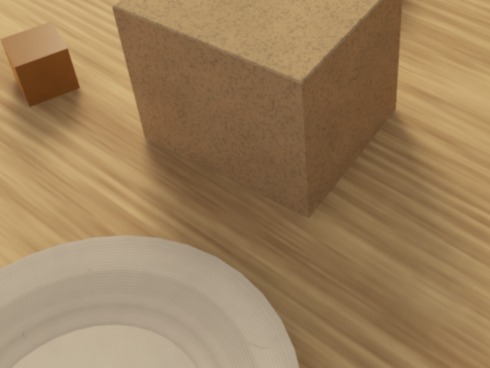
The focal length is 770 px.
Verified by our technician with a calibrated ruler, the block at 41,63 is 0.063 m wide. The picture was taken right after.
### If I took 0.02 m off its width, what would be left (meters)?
0.043 m

